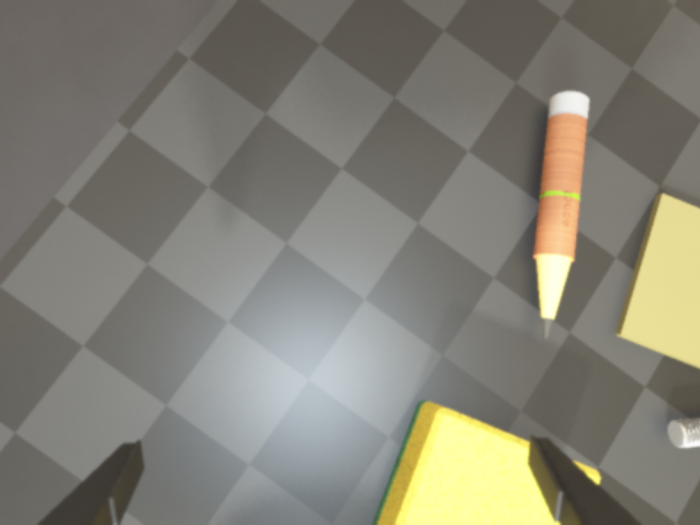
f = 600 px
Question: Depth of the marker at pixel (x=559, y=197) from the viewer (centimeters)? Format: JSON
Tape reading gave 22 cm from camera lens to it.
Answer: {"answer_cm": 22}

